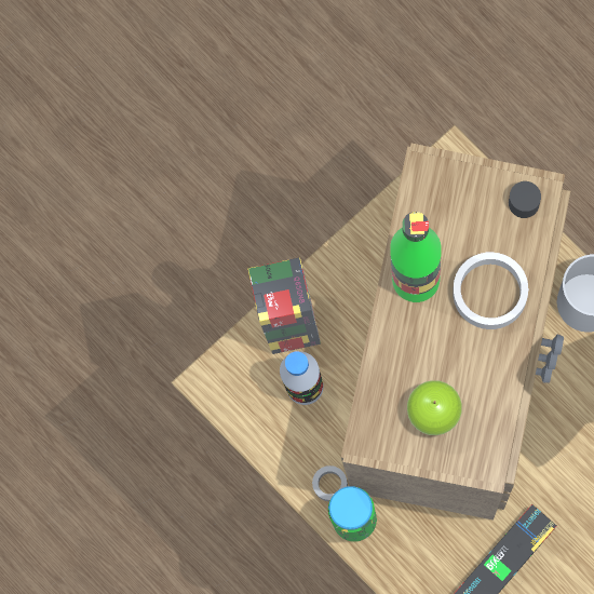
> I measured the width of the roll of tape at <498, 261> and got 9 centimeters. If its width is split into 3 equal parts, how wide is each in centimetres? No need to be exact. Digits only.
3
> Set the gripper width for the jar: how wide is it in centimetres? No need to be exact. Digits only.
6
